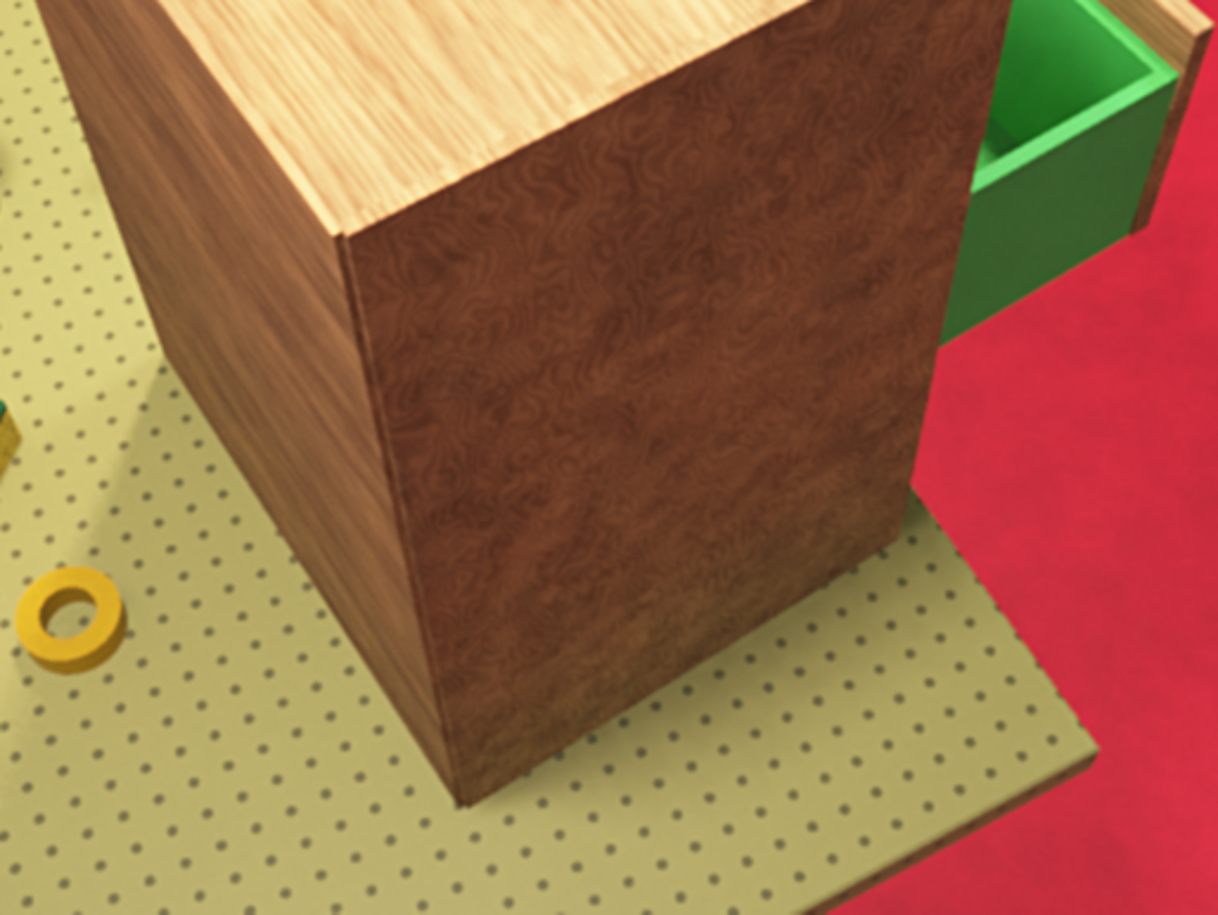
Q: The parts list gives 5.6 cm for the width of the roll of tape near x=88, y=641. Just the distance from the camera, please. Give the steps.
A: Physical size ≈ 5.6 cm (your figure)
Endpoints: (25, 643), (120, 596)
Size in the image = √((120 - 25)² + (643 - 596)²) = 106 px
Focal length ≈ 1980 px
Depth = focal length × physical size / size in the image = 1980 × 5.6 / 106 = 104.6 cm
